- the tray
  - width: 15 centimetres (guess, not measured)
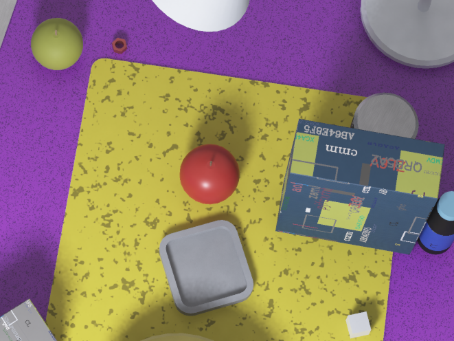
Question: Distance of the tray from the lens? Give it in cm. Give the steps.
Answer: True span ≈ 9.2 cm
Endpoints: (167, 279), (244, 255)
Apparent span = √((244 - 167)² + (279 - 255)²) = 81 px
Focal length ≈ 1800 px
Distance = focal length · true span / apparent span = 1800 · 9.2 / 81 = 204.4 cm
